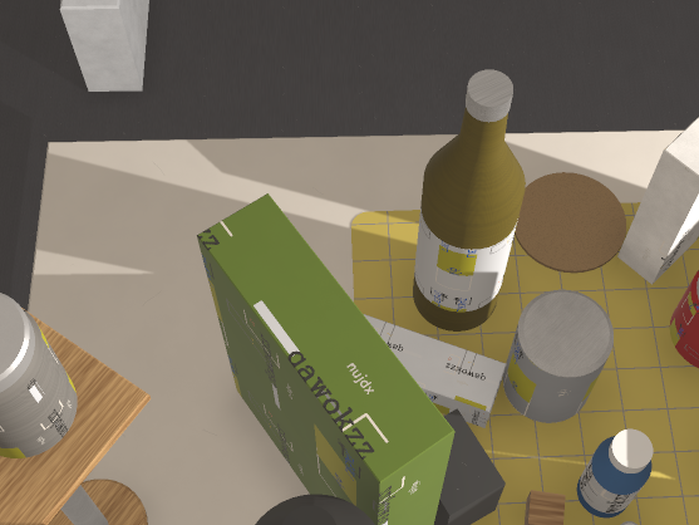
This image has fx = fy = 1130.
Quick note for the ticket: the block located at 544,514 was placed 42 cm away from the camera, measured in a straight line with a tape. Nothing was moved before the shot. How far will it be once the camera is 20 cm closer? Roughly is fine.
22 cm
